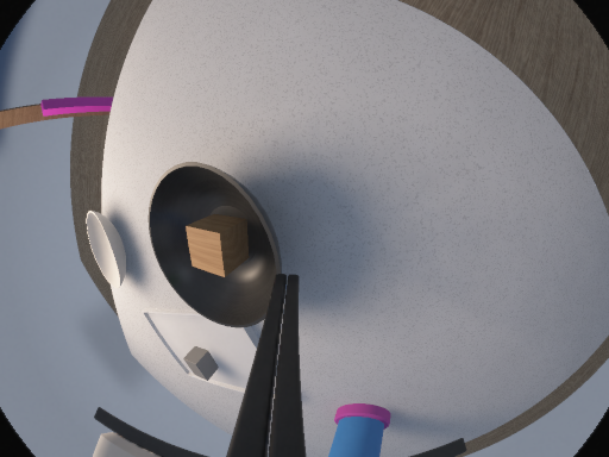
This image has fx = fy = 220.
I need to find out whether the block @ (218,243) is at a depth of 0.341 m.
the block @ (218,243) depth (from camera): 0.164 m
